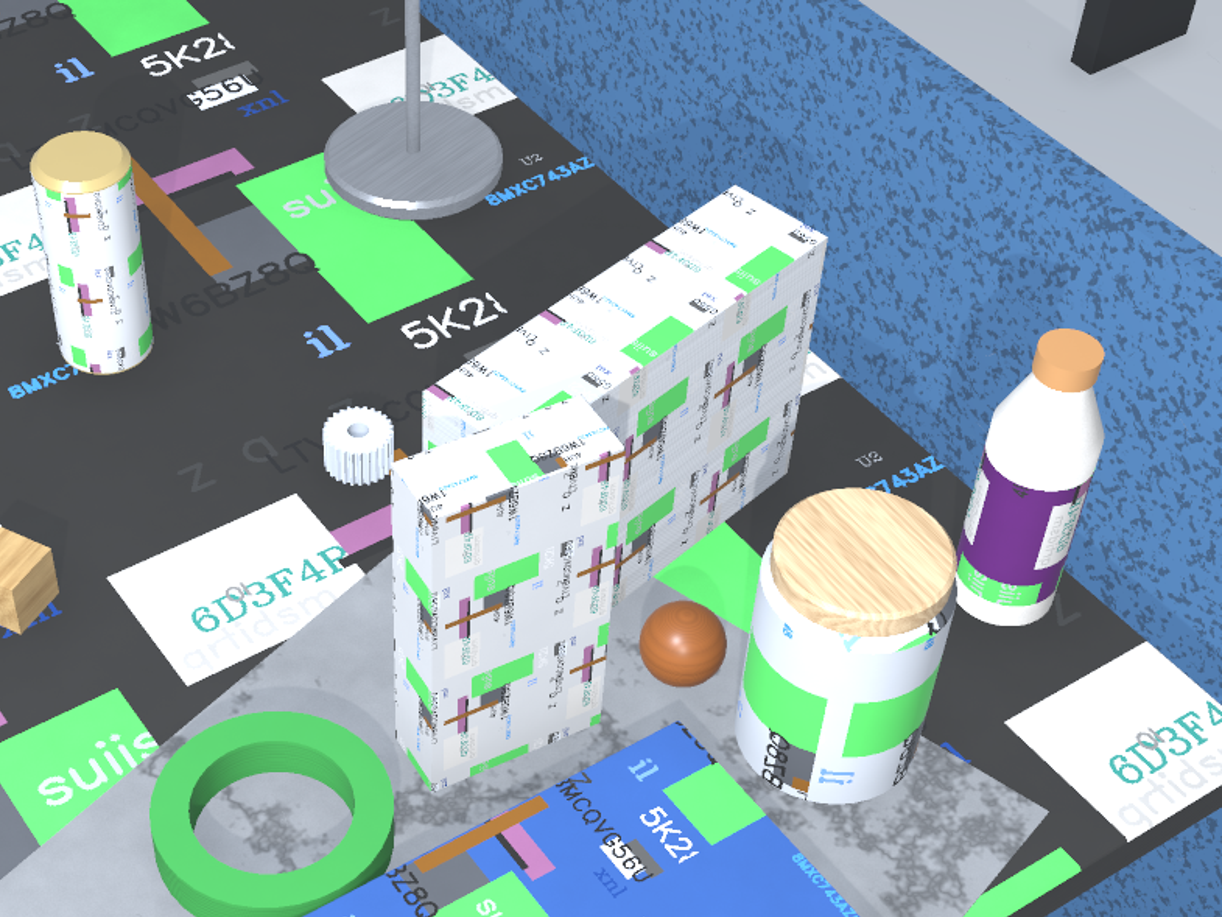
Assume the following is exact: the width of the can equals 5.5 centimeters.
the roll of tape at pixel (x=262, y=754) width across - 12.1 centimeters
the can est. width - 5.5 centimeters
